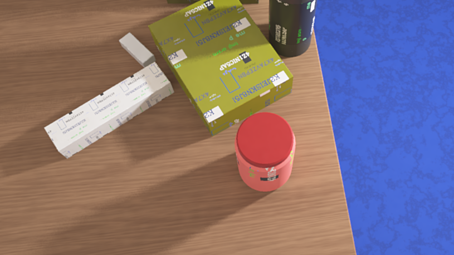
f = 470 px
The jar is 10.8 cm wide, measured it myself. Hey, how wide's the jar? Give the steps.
Physical span ≈ 10.8 cm, as given
Answer: 10.8 cm
